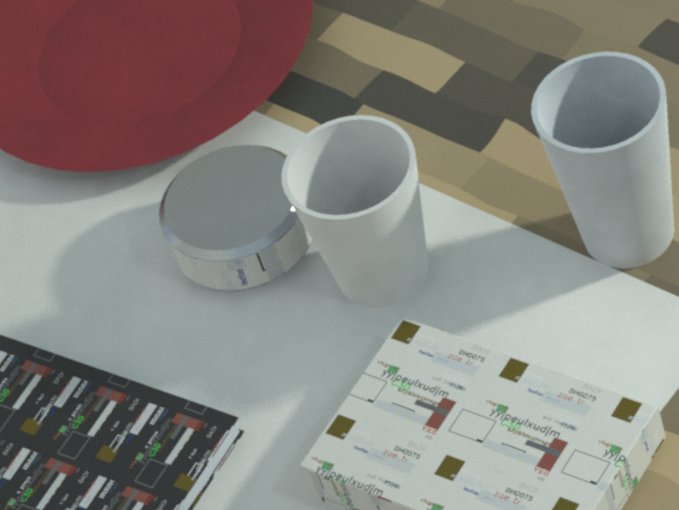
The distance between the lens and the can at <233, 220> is 1.62 meters.
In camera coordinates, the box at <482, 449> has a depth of 1.49 meters.
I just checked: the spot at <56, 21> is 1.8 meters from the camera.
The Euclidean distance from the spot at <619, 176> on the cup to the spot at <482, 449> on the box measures 0.16 meters.
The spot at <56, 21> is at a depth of 1.8 meters.
